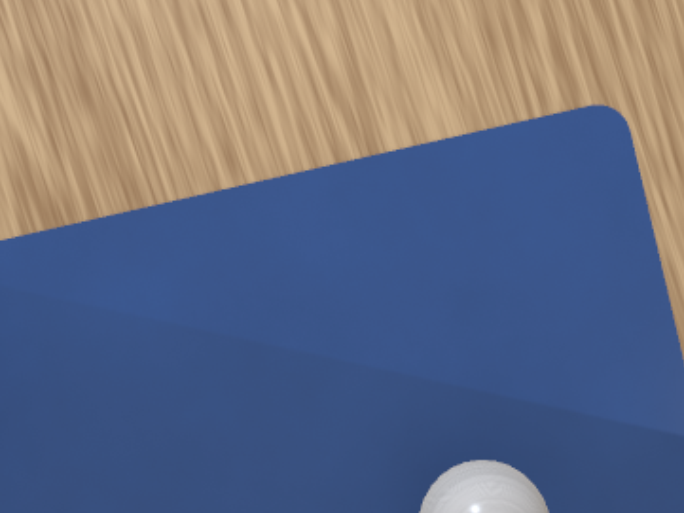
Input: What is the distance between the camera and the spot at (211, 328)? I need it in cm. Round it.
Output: 27 cm
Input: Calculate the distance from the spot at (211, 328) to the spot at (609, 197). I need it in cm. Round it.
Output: 15 cm
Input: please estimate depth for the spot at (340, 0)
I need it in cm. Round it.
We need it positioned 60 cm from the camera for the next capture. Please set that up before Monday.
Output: 27 cm
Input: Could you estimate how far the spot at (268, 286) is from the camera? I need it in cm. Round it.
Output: 27 cm
